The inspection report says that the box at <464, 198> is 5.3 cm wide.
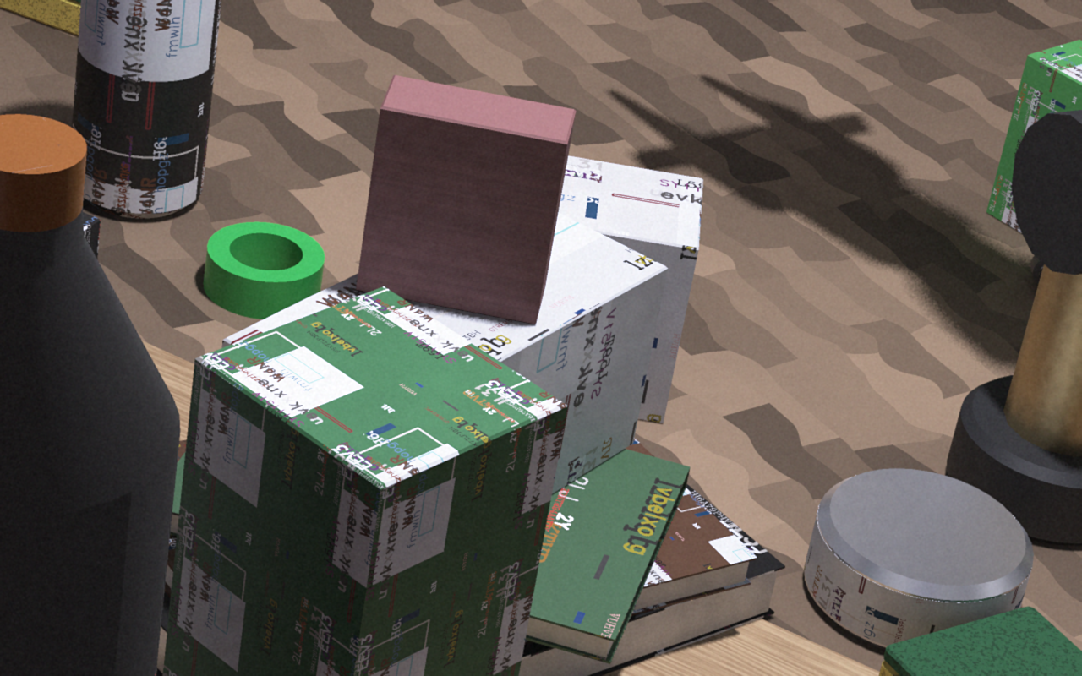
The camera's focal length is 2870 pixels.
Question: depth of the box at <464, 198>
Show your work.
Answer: True size = 5.3 cm, as given
Opposite edges: (370, 181), (557, 217)
Apparent size = √((557 − 370)² + (217 − 181)²) = 190 px
Depth = focal length × true size / apparent size = 2870 × 5.3 / 190 = 80.1 cm
